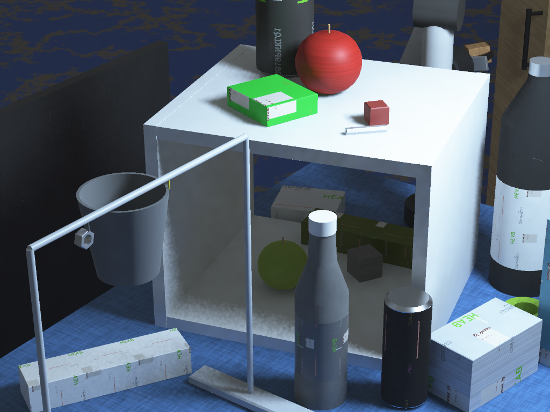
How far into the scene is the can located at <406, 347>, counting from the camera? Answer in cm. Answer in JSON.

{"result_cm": 137.4}

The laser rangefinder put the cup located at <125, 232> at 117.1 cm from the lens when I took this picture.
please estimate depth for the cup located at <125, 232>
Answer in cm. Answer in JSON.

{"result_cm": 117.1}

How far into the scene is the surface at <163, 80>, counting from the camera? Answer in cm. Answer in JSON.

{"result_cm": 215.7}

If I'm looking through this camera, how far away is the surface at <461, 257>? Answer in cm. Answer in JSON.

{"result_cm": 160.7}

